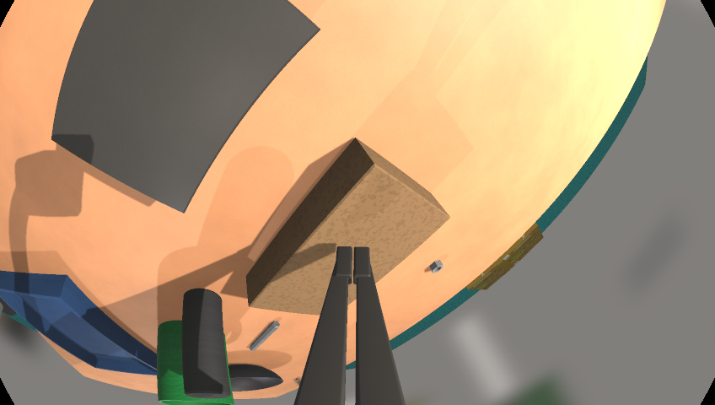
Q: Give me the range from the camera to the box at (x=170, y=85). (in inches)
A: 1.9 inches
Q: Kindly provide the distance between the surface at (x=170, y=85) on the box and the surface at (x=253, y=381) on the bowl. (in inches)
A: 18.5 inches
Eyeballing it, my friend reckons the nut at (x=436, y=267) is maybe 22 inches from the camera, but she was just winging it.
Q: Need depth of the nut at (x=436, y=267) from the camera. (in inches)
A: 9.4 inches
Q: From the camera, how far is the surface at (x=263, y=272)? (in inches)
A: 5.5 inches
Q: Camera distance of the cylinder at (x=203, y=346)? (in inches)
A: 4.8 inches
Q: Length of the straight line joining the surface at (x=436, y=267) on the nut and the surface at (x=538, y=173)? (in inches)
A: 5.8 inches
